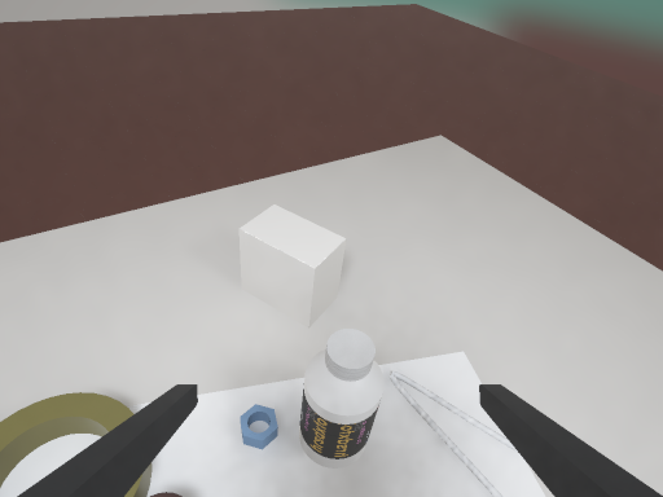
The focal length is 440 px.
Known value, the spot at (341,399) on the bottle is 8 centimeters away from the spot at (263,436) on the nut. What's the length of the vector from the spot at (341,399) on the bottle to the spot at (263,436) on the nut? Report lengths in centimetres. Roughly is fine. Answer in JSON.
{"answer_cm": 8}

